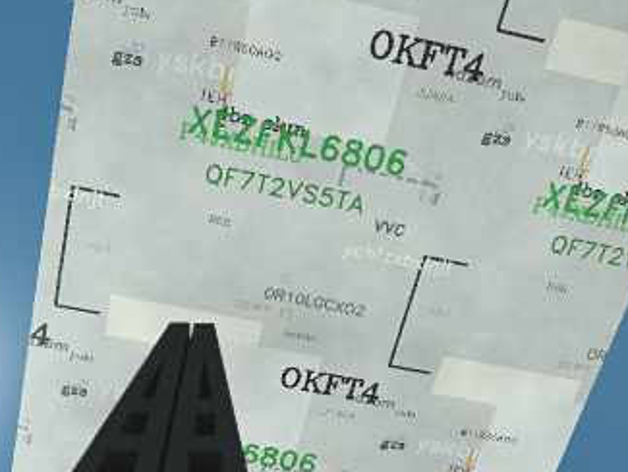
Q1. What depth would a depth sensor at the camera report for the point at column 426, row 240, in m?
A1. 0.21 m

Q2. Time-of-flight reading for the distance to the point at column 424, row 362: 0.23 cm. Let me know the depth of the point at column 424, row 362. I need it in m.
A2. That 0.23 cm doesn't fit this picture. I'd estimate 0.228 m.

